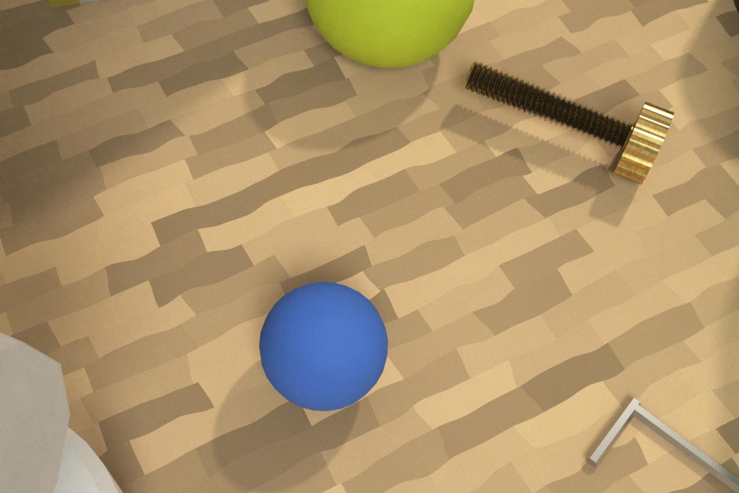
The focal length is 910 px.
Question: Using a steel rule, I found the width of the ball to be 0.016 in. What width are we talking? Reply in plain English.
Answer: That 0.016 in doesn't fit this picture. I'd estimate 1.5 in.

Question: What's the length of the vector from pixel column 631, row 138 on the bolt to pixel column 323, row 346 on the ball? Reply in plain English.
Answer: Roughly 5.5 in in a straight line.

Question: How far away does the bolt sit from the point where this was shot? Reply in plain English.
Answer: The depth is 12.7 in.

